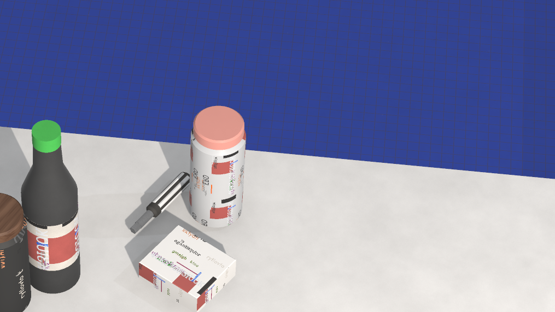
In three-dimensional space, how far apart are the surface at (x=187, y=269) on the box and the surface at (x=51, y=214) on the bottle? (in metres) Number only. 0.18
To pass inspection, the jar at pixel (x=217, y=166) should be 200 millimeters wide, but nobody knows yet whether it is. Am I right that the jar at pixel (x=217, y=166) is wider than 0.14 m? No.
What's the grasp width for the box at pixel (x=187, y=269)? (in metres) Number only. 0.09
